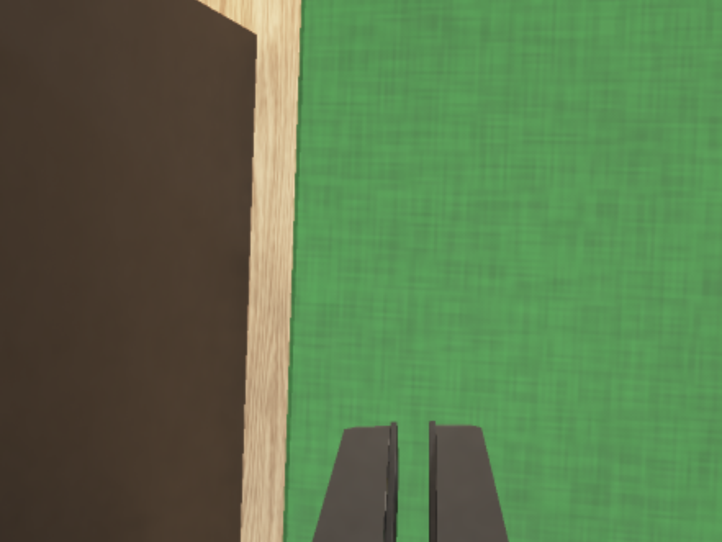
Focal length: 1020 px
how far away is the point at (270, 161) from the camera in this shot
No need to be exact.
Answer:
116 cm
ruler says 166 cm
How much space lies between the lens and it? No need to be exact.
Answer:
166 cm
